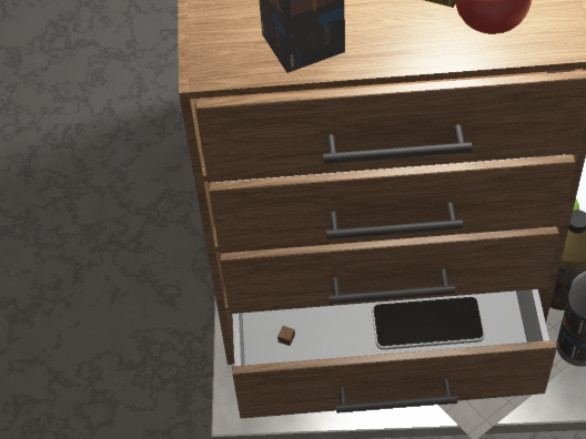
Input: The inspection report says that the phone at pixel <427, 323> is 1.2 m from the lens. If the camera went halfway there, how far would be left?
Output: That comes to 0.6 m.
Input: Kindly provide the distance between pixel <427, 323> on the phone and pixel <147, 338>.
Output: 0.87 m
